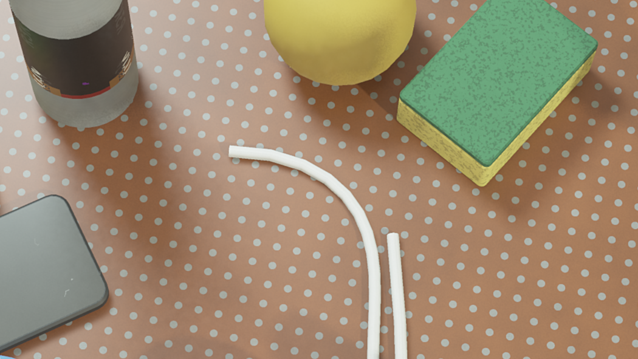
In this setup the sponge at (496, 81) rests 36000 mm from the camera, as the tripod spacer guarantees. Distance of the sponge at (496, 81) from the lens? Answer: It looks closer to 1104 mm, so I'd double-check that 36000 mm.
